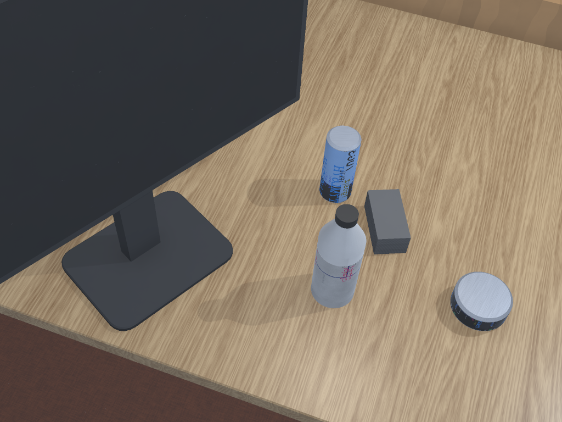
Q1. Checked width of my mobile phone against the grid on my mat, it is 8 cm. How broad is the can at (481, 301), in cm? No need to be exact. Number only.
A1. 8

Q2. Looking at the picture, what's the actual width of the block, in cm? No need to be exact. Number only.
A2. 6

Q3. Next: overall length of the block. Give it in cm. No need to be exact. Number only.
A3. 10

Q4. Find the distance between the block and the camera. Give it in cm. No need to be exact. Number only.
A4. 110

